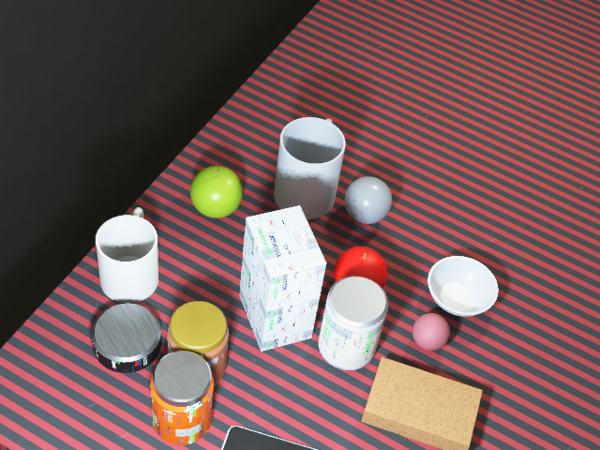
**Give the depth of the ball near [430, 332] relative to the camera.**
I'd estimate 124 cm.

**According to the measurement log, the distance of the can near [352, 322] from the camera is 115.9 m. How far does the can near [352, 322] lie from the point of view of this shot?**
I think there's been a mix-up: it looks like 115.9 cm, not 115.9 m.

